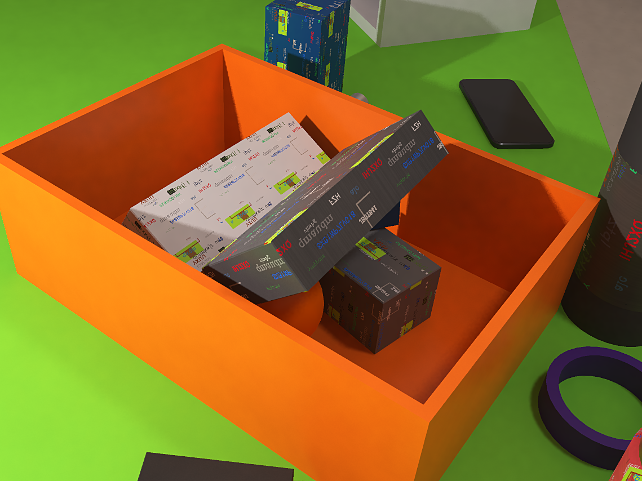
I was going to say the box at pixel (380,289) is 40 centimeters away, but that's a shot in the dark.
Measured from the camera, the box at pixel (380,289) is 54.8 centimeters away.
